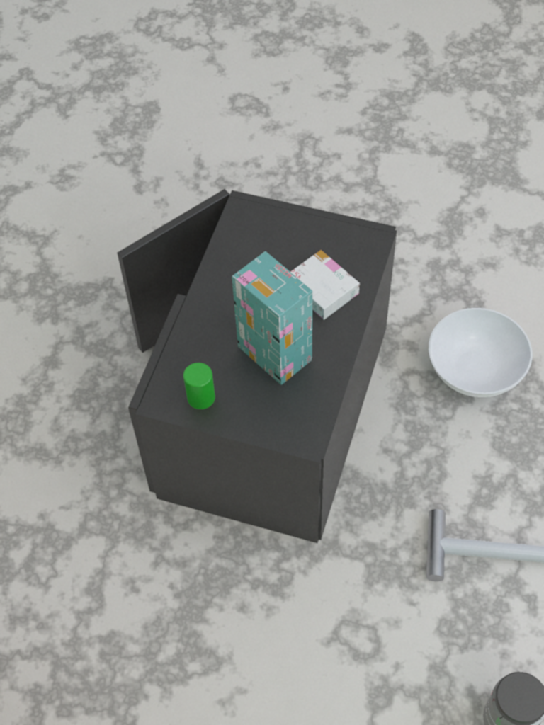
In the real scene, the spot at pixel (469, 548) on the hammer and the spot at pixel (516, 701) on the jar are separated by 0.28 meters, point to point.
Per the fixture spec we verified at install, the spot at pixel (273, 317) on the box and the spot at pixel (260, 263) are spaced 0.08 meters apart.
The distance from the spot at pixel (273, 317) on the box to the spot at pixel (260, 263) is 0.08 meters.
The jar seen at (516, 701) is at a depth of 1.47 meters.
